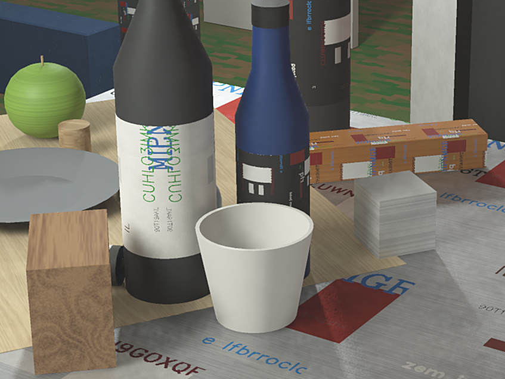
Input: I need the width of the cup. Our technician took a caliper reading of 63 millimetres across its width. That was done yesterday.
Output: 63 millimetres.
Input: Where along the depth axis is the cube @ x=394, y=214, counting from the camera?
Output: 966 millimetres.
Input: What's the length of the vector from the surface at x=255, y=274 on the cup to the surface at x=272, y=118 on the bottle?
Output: 108 millimetres.
